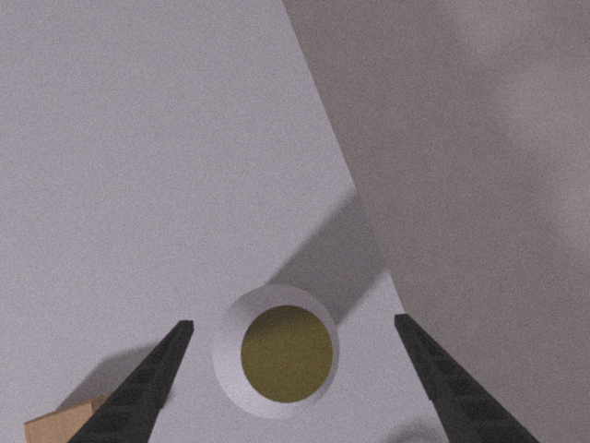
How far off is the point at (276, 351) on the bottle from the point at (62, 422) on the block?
Approx. 0.146 m
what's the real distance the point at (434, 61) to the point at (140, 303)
Approx. 1.391 m
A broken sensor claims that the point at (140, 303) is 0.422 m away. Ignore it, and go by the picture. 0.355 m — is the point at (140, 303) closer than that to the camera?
Yes
